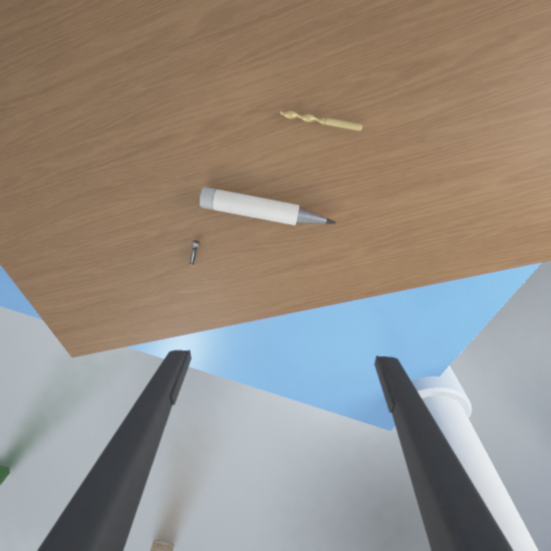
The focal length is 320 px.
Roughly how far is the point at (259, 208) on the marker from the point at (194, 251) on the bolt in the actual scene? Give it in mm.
86
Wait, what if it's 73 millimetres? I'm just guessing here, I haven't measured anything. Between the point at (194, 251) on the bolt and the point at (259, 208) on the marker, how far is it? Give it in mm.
86
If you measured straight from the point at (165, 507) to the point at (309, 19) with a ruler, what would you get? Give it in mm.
2838
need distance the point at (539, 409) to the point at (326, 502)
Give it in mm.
1369
